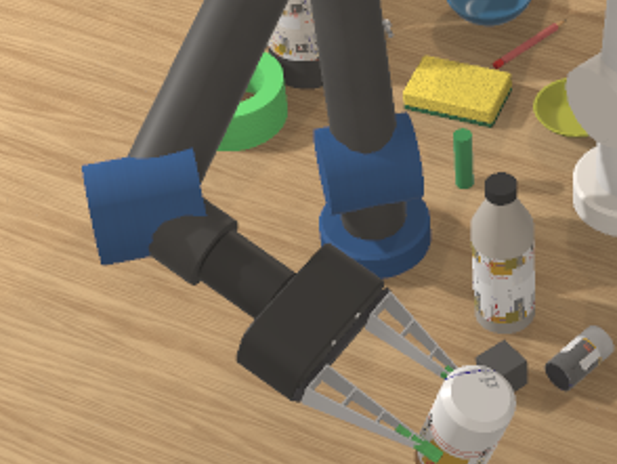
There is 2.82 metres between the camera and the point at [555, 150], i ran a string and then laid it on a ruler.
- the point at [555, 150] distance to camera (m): 2.82
